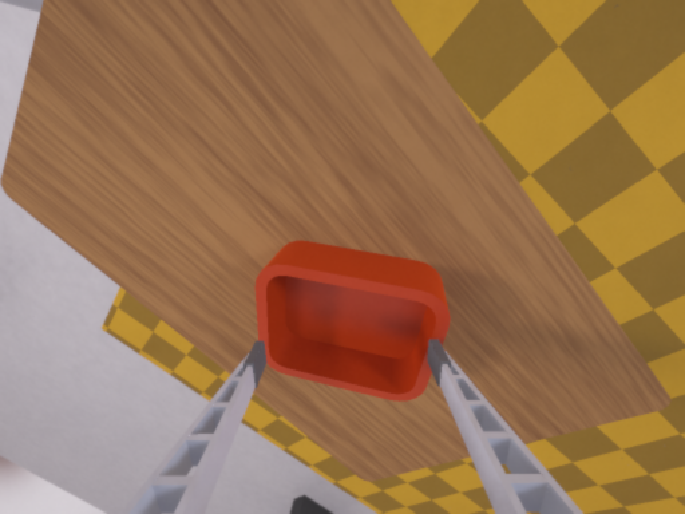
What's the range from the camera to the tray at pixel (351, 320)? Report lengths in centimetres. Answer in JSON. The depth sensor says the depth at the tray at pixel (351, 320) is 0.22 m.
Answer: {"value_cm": 22}
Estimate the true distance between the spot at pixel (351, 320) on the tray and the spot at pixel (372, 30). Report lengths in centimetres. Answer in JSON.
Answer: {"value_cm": 18.3}
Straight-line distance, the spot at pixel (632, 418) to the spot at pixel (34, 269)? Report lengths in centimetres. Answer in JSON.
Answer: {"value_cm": 216.5}
